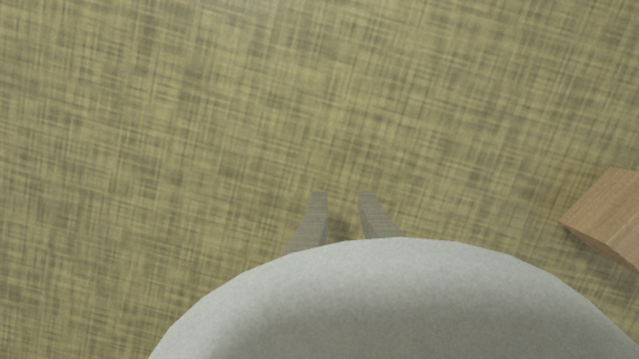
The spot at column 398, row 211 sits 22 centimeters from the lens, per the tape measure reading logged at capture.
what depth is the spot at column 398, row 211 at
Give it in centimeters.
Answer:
22 cm
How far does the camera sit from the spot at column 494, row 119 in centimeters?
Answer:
20.7 cm
